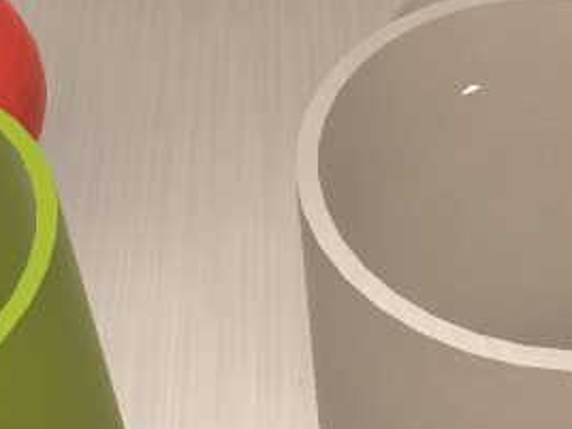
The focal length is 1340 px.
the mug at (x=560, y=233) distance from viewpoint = 24 cm
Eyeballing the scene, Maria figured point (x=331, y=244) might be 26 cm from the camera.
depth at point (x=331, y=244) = 17.2 cm
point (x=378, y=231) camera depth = 22.5 cm
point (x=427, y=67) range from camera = 20.7 cm
